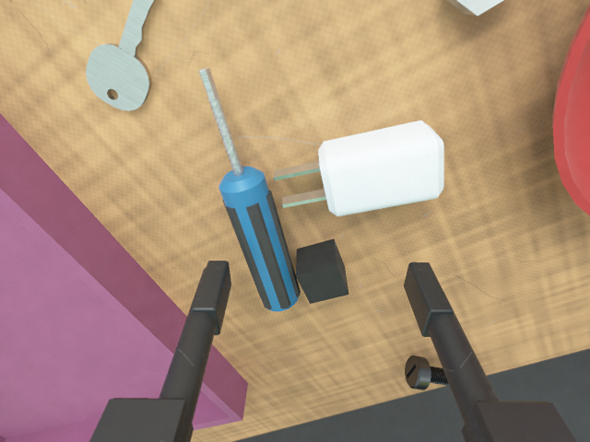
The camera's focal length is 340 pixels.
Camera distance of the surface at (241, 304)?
That's 193 millimetres.
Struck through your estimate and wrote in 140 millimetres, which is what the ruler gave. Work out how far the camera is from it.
140 millimetres, going by the figure you gave.
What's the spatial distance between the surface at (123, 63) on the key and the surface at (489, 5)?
87 millimetres
